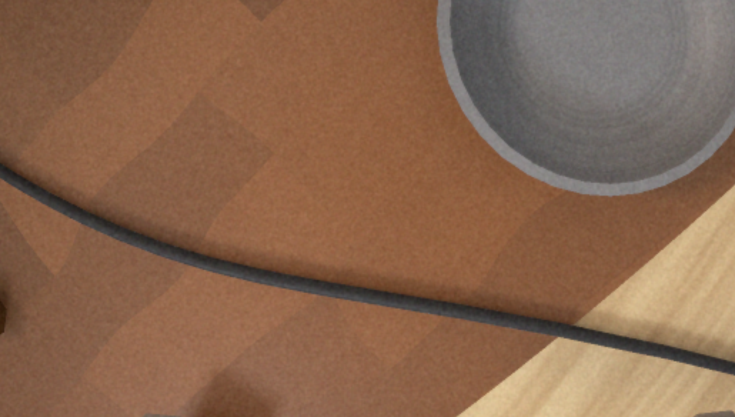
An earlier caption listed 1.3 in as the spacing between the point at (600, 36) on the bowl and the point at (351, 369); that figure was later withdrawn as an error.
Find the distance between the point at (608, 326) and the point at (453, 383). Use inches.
1.9 in.

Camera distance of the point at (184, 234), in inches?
6.8 in.

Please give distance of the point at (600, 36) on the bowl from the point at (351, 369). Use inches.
4.6 in.

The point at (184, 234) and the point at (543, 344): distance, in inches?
4.3 in.

